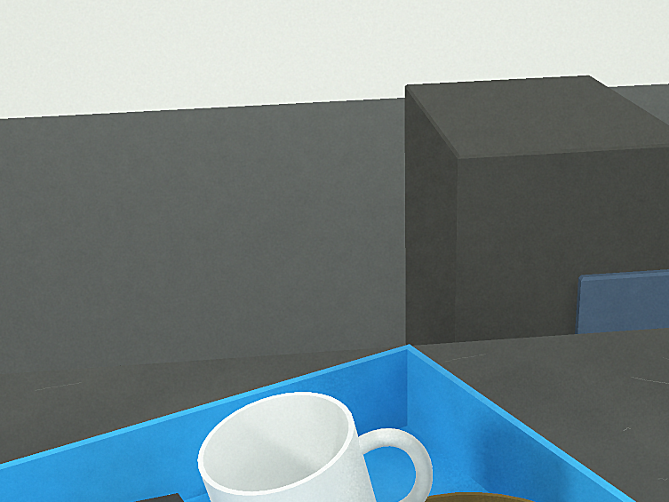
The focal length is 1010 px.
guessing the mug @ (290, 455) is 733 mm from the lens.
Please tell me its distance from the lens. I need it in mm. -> 625
